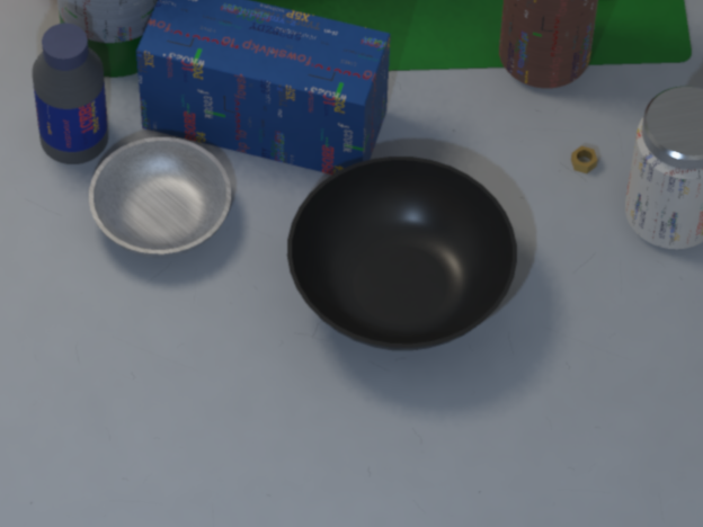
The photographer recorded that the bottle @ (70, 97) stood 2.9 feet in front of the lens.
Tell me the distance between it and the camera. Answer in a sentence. That's 2.9 feet.
